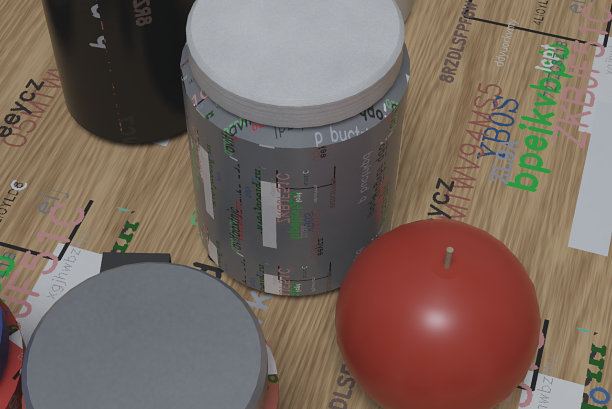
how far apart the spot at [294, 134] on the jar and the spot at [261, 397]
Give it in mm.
101 millimetres
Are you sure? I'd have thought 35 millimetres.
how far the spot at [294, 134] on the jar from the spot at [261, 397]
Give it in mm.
101 millimetres
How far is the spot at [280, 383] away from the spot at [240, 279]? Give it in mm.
50 millimetres
